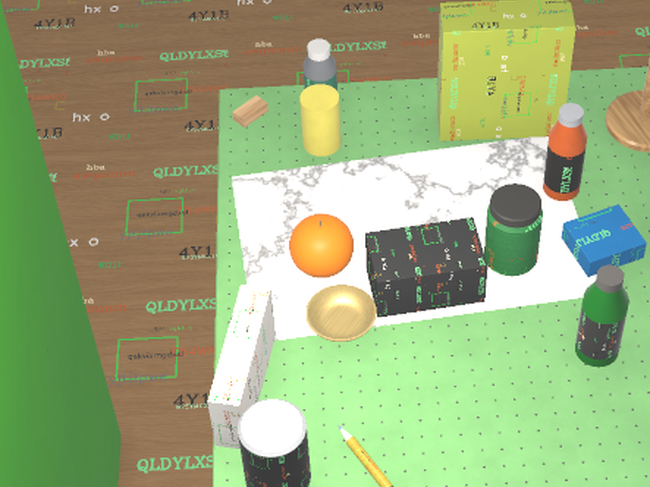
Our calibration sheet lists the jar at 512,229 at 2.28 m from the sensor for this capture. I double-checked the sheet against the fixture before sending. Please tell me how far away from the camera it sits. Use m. 2.28 m.
